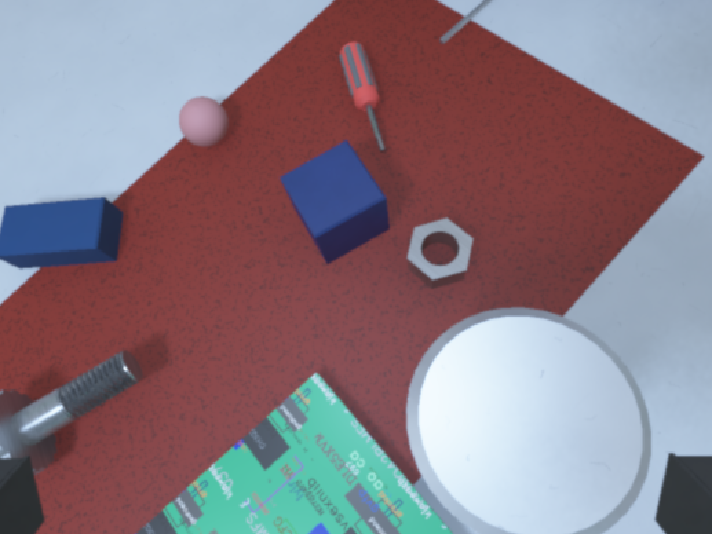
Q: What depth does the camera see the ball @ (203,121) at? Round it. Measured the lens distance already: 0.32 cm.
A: I think there's been a mix-up: it looks like 0.32 m, not 0.32 cm.
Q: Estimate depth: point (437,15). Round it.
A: ~0.36 m
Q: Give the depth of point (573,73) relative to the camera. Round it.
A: ~0.33 m
